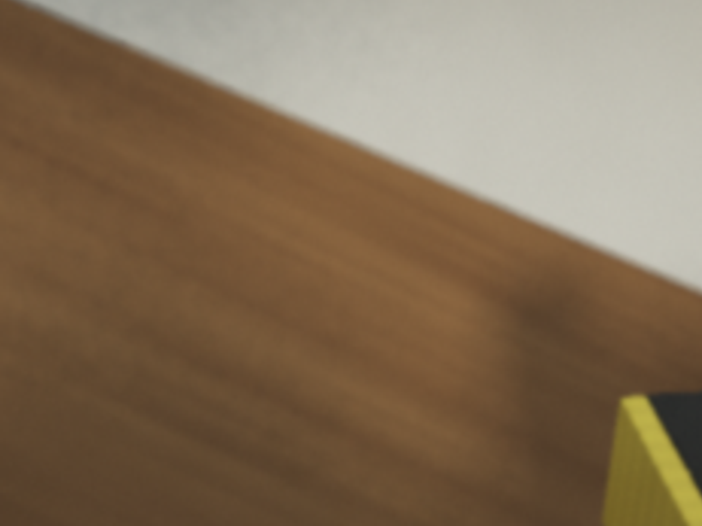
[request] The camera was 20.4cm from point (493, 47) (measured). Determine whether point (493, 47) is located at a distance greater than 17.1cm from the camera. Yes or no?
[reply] Yes
